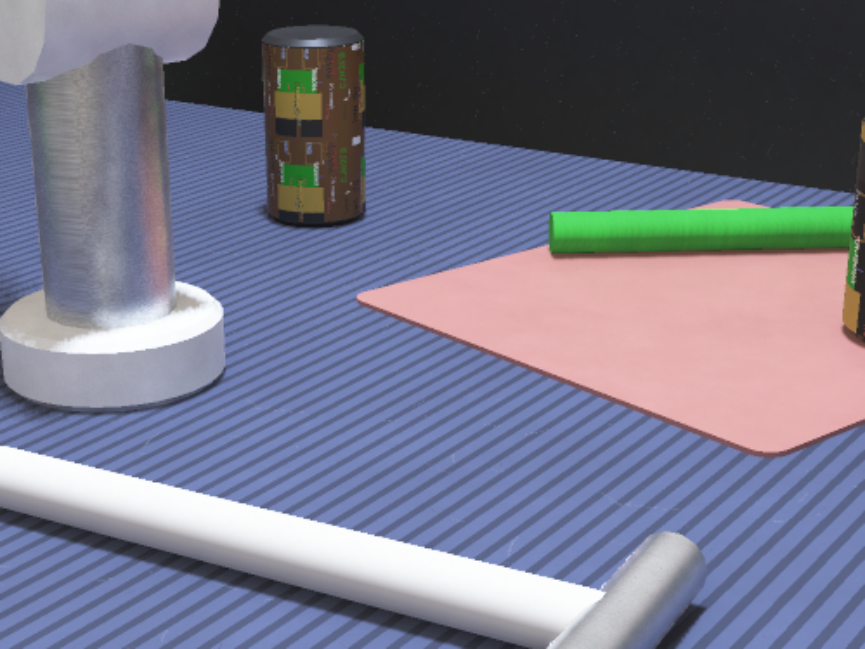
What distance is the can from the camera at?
1038 mm.
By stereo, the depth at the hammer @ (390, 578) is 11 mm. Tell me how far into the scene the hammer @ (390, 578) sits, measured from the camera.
11 mm can't be right. It looks like about 572 mm.
